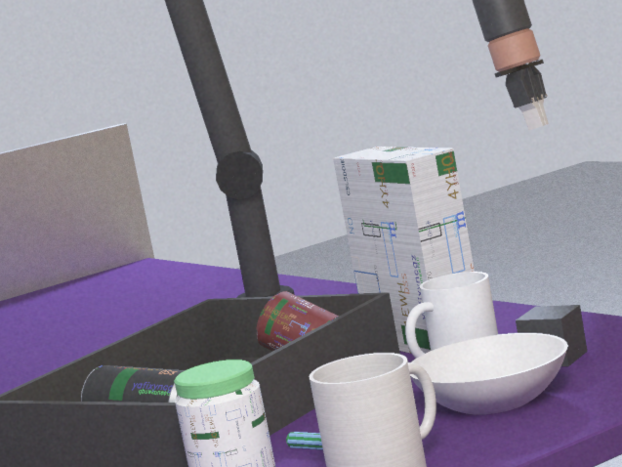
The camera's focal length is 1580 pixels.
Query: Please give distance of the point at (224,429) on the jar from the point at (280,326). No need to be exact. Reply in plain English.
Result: 0.3 meters or so.
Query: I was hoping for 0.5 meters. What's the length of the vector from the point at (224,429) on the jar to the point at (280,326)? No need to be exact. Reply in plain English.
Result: roughly 0.3 meters
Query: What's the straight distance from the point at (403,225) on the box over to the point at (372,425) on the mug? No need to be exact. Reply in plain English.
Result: Roughly 0.4 meters in a straight line.
